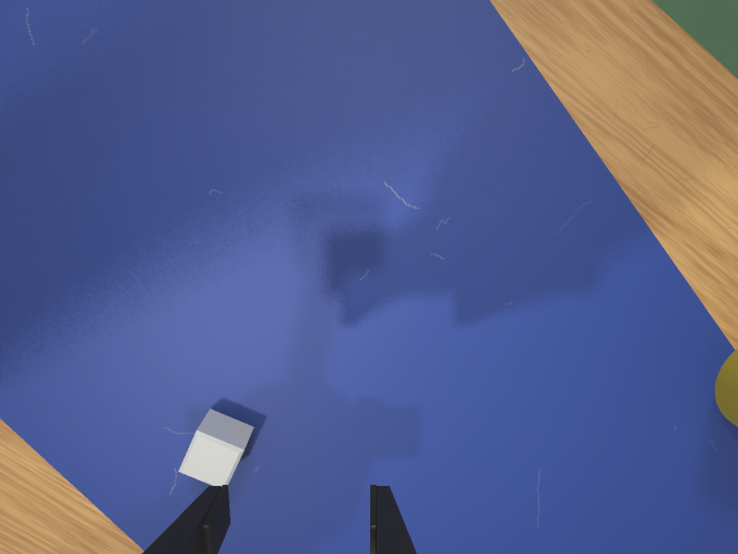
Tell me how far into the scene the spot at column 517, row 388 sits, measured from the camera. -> approx. 23.7 cm
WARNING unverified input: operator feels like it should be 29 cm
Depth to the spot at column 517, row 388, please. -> approx. 23.7 cm
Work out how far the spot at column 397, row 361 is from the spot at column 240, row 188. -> approx. 10.5 cm
